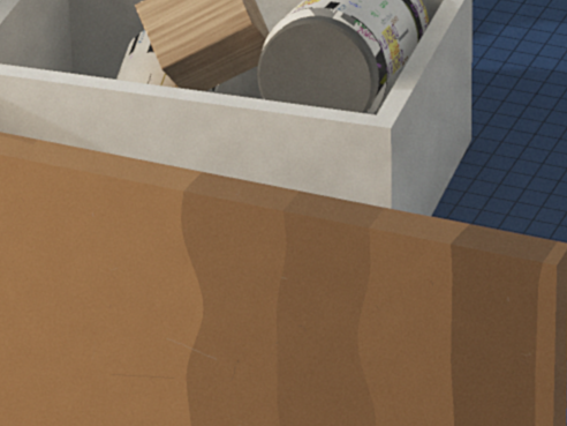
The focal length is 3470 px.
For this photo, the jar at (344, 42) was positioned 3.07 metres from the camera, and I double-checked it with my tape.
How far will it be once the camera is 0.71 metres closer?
It works out to 2.36 metres.
